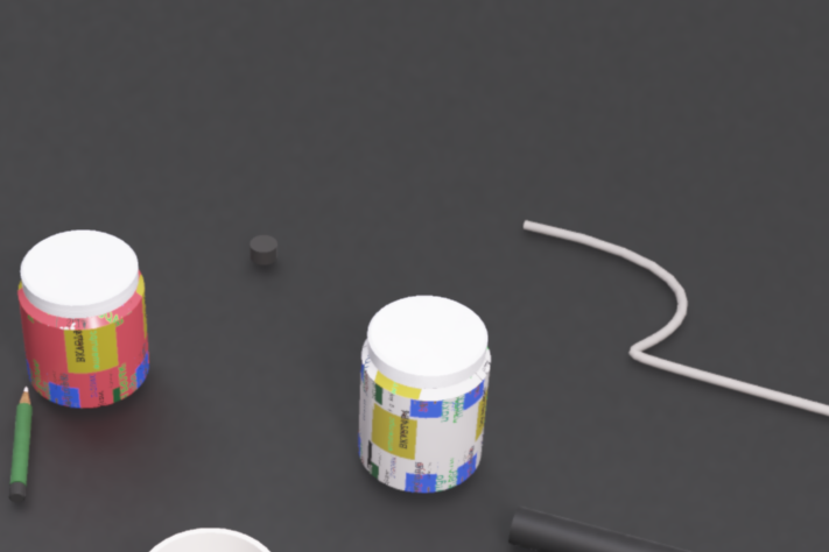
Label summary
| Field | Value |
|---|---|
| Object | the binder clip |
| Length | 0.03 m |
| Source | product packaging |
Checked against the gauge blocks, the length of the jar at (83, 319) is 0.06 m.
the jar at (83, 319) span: 0.06 m
